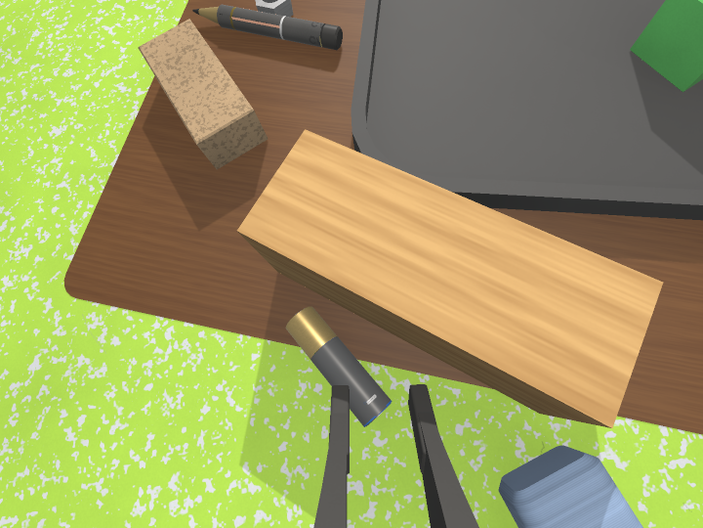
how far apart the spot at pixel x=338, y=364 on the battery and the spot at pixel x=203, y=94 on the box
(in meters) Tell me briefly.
roughly 0.141 meters
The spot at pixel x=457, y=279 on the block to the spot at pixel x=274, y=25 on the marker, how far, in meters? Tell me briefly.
0.18 meters
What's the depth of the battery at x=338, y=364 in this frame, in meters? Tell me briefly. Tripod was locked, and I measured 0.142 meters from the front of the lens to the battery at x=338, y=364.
The camera is 0.142 meters from the battery at x=338, y=364.
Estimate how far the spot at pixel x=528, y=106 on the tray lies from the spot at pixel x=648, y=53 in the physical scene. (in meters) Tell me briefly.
Straight line: 0.062 meters.
